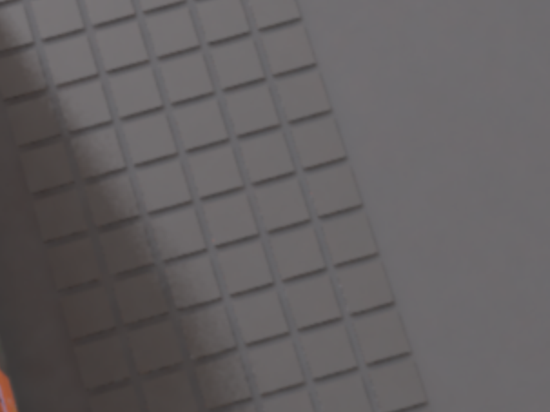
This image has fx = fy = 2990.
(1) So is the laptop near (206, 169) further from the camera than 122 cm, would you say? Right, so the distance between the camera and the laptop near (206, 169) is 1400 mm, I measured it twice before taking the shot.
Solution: Yes
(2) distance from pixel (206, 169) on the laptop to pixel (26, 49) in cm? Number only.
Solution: 10.7
